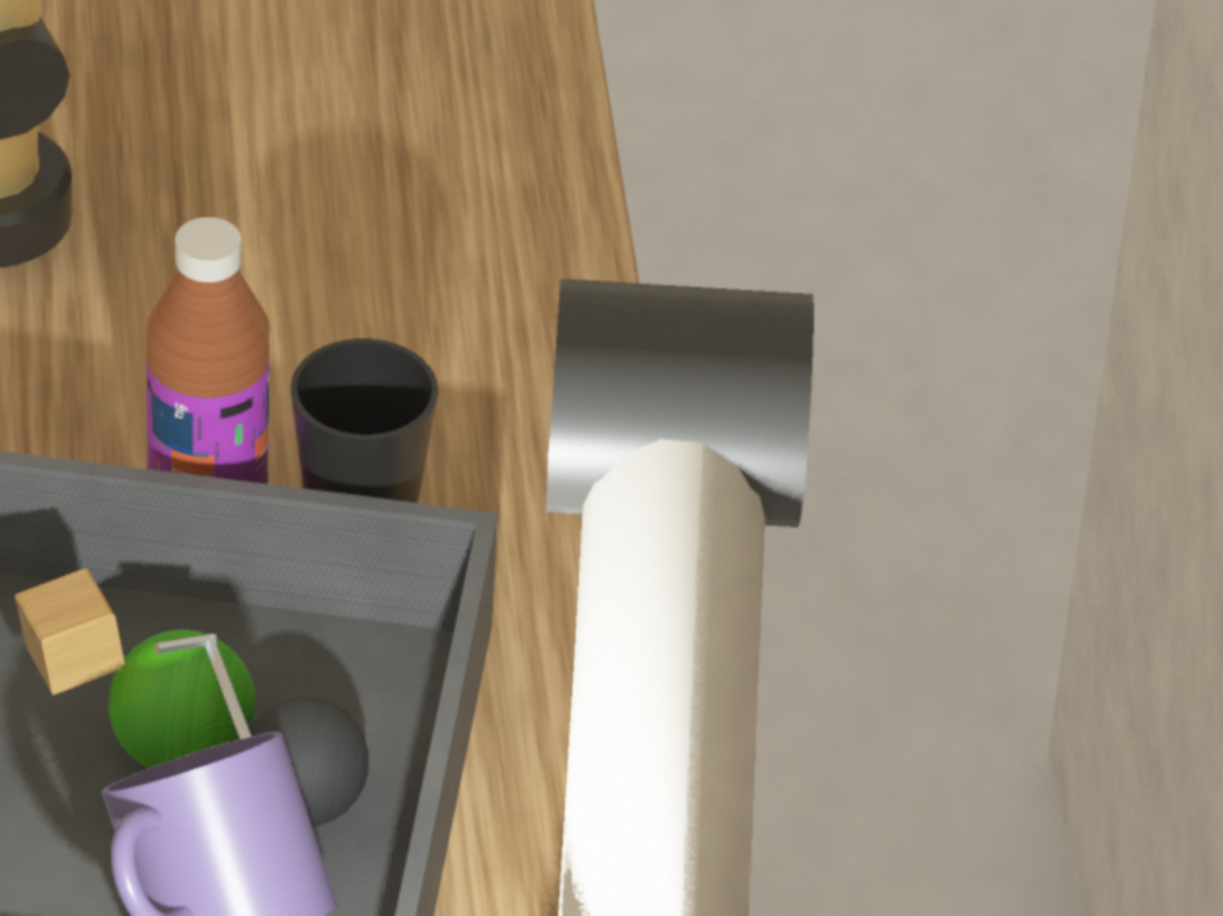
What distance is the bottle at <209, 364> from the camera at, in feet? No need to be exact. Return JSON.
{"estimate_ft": 9}
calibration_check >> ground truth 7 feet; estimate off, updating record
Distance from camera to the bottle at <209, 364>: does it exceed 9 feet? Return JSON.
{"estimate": false}
